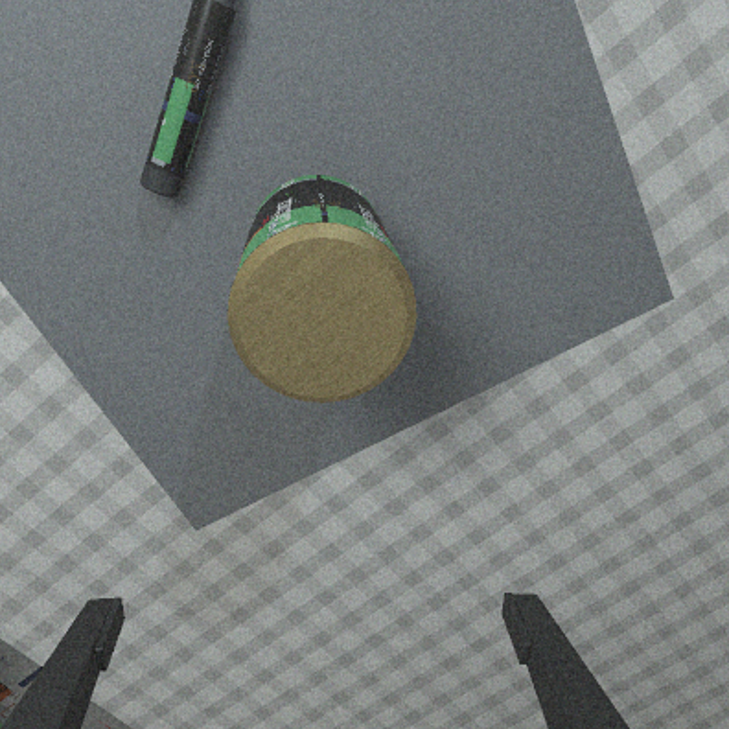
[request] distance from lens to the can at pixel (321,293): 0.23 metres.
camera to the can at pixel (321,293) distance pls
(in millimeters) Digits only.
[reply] 230
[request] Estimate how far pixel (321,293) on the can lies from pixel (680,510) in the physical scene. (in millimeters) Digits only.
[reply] 315
